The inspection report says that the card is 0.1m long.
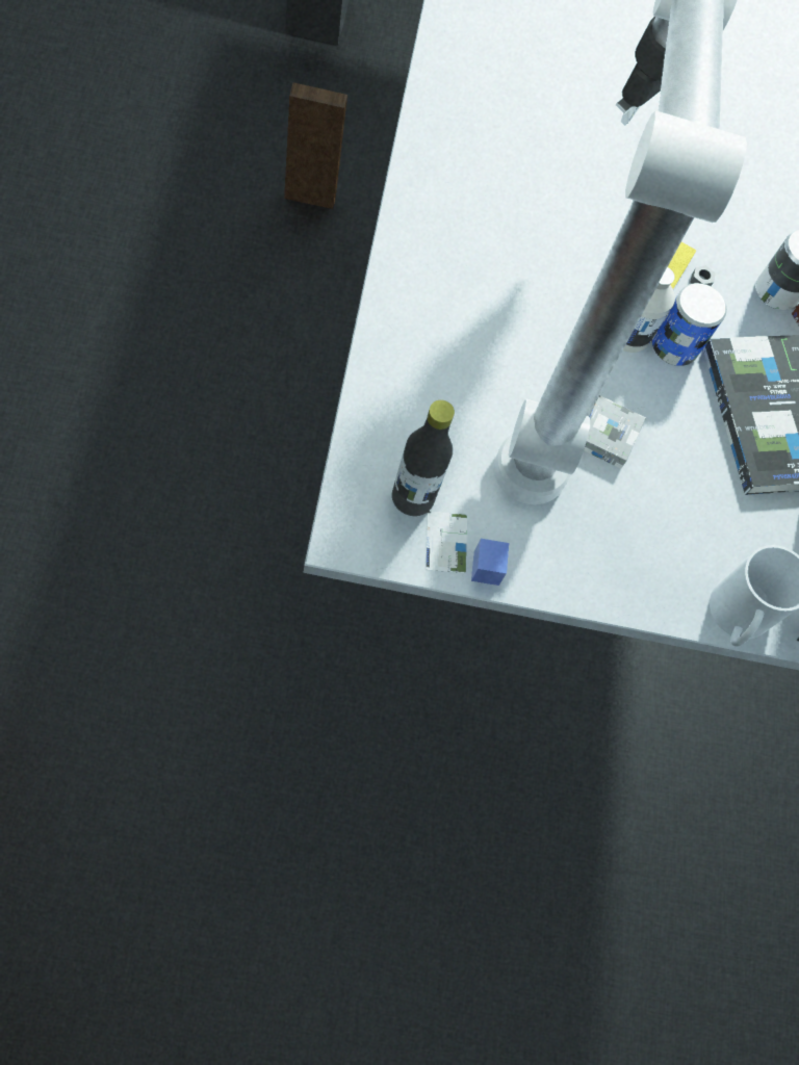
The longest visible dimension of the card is 0.1m.
